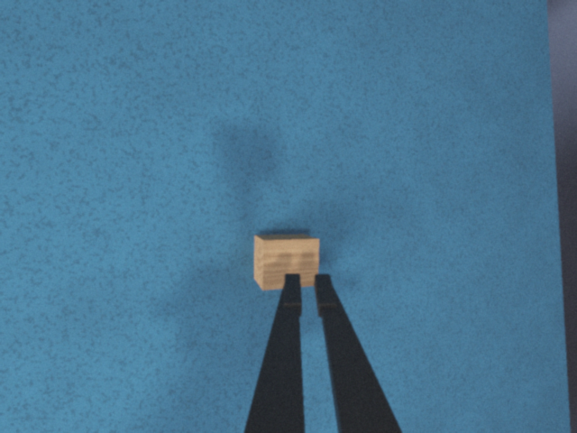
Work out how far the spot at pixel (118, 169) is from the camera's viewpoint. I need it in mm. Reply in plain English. The depth at the spot at pixel (118, 169) is 145 millimetres.
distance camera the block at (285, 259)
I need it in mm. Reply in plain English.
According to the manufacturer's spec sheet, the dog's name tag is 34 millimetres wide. Seen from the camera, the block at (285, 259) lies at a depth of 151 millimetres.
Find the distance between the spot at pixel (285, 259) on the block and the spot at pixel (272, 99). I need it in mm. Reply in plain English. Measured in 3D, the distance from the spot at pixel (285, 259) on the block to the spot at pixel (272, 99) is 103 millimetres.
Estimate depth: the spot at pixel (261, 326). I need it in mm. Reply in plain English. The depth at the spot at pixel (261, 326) is 175 millimetres.
